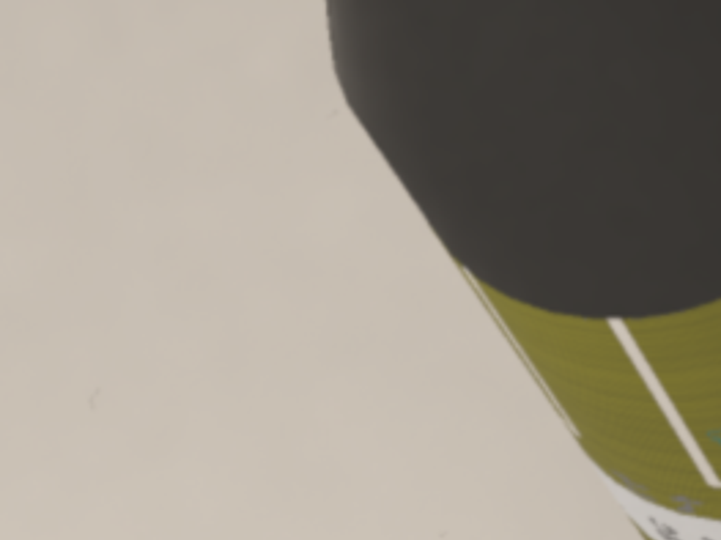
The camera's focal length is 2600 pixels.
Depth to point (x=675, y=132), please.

24.8 centimetres.

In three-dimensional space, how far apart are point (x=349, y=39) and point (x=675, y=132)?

3.5 centimetres.

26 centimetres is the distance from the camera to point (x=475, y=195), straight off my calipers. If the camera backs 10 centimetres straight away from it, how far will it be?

36 centimetres.

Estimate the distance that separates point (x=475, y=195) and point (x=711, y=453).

5.4 centimetres.

